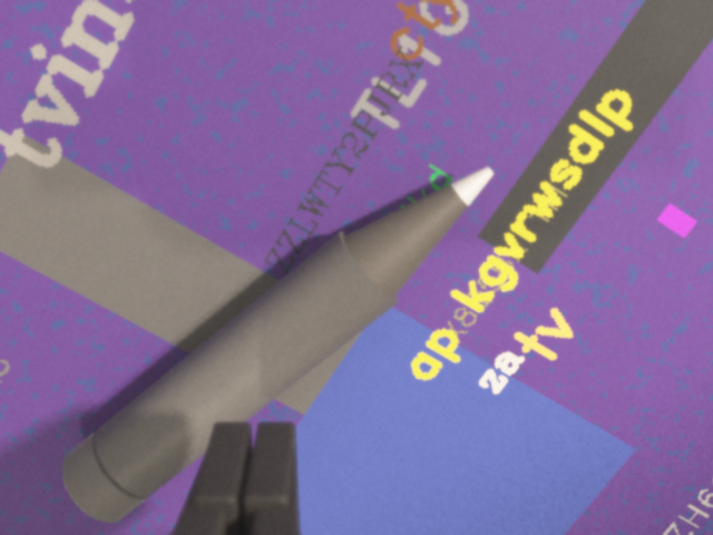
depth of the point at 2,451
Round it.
7 inches
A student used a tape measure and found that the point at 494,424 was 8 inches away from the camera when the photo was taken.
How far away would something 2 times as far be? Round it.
16 inches
